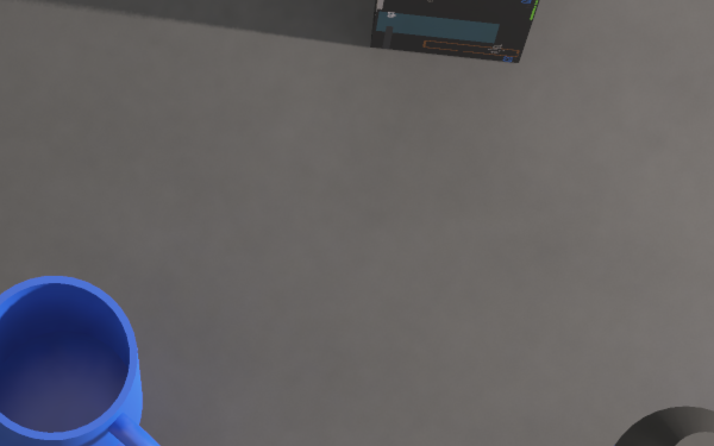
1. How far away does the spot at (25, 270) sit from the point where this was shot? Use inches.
51.4
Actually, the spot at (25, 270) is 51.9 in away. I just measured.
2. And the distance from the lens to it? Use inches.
51.9
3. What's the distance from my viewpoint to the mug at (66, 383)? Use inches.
51.3
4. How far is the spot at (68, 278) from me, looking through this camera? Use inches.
48.1
